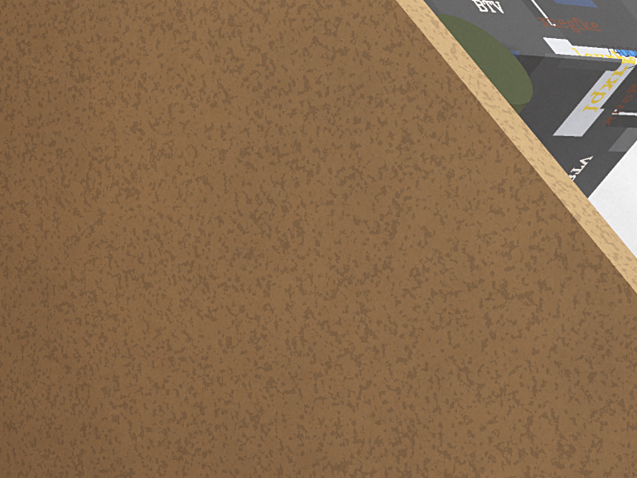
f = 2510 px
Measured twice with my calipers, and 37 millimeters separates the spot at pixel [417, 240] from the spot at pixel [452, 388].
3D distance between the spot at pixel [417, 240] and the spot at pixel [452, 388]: 37 millimeters
